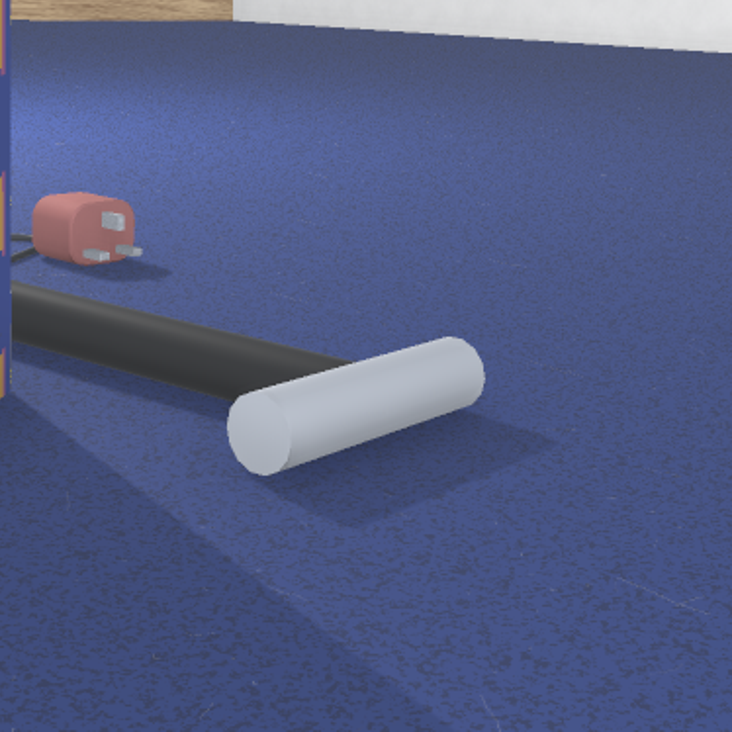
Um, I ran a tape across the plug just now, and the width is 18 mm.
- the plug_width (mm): 18
